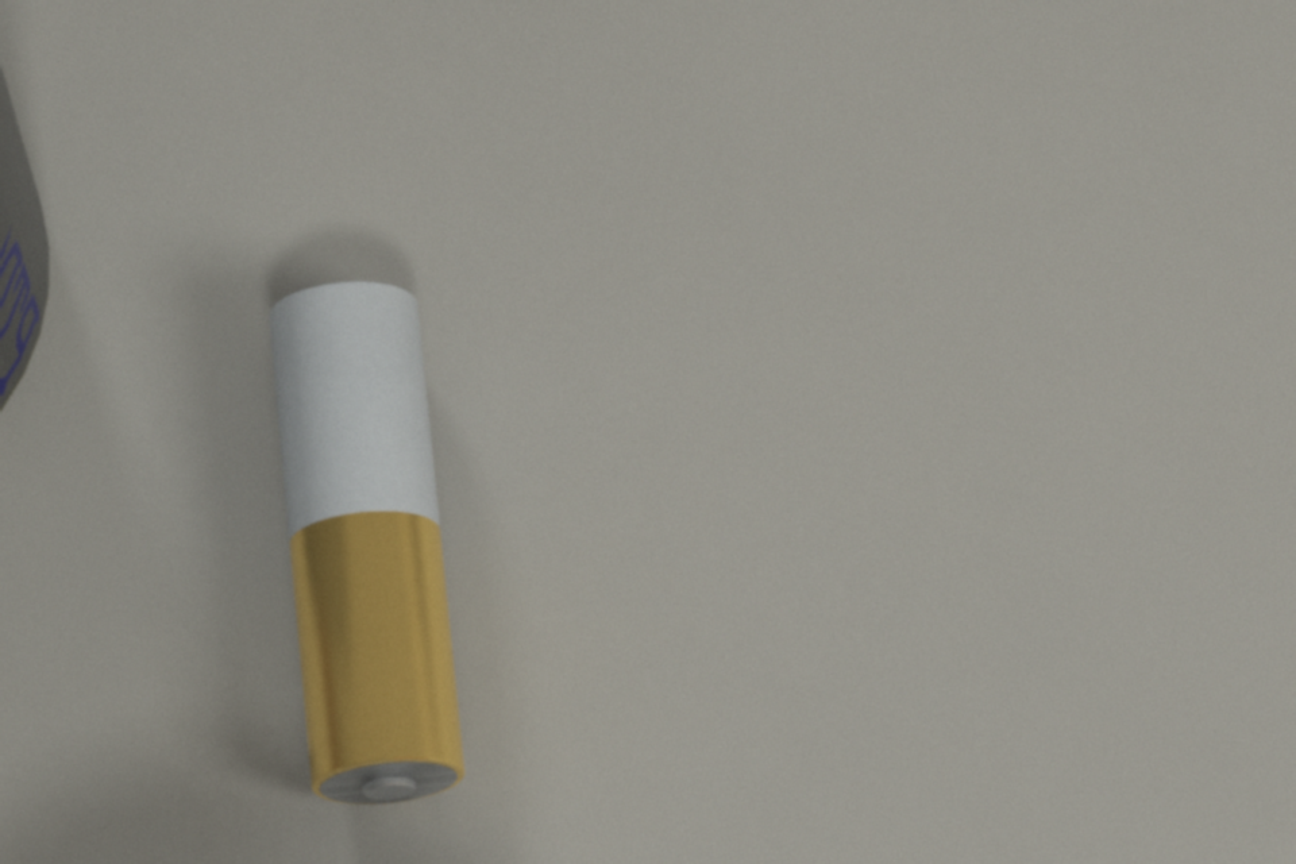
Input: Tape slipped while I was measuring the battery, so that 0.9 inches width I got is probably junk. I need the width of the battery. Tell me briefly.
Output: Probably around 0.8 inches.
